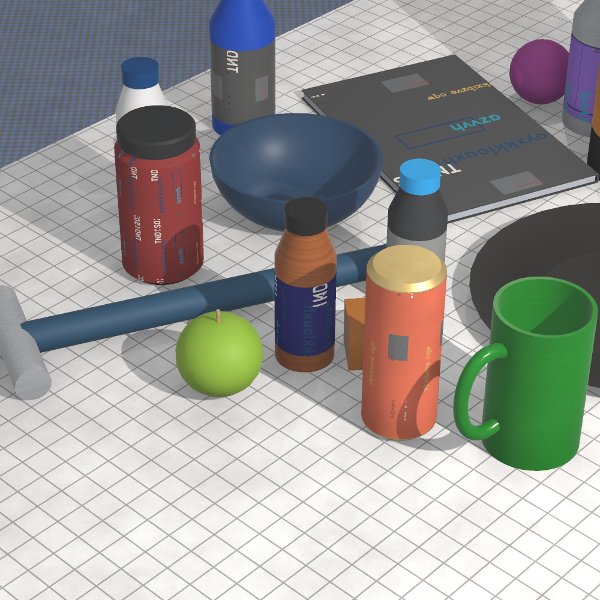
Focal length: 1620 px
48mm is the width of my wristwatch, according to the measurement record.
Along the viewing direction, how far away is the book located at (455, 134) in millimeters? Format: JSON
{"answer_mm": 1450}
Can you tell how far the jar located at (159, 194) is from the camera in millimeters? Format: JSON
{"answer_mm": 1220}
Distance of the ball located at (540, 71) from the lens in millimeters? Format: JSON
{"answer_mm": 1474}
